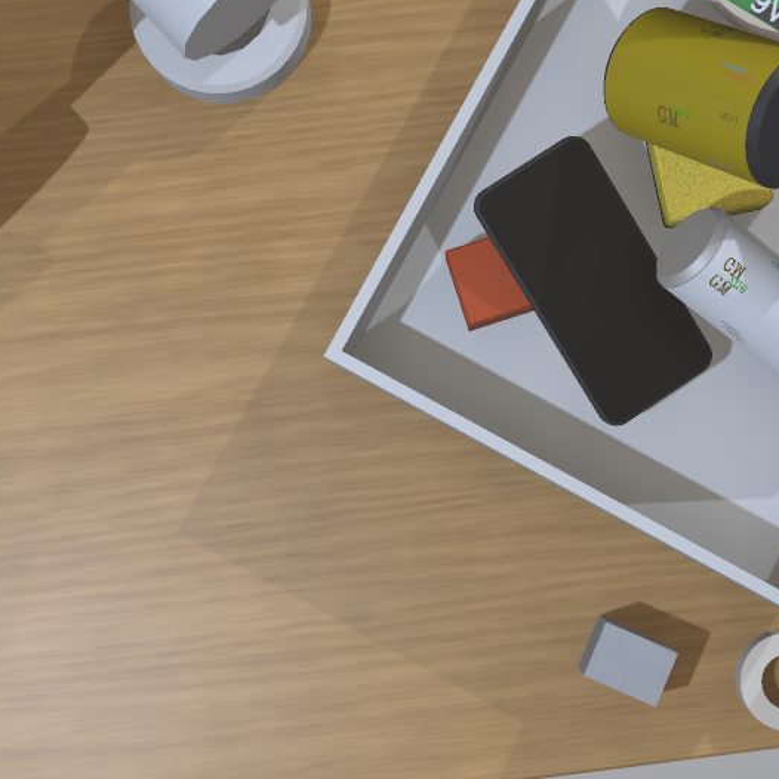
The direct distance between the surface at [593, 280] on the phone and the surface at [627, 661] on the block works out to 21.4 cm.
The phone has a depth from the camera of 95.5 cm.
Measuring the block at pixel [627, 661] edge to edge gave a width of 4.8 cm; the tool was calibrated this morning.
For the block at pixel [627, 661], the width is 4.8 cm.
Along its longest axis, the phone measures 15.6 cm.
